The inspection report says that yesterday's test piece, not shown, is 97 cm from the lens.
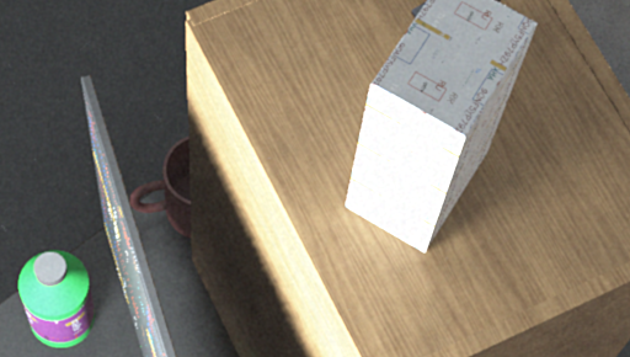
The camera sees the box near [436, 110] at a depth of 96.5 cm.
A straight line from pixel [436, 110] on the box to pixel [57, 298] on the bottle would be 65.7 cm long.
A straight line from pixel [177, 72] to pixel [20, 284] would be 124.4 cm long.
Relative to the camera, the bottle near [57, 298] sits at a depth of 152 cm.
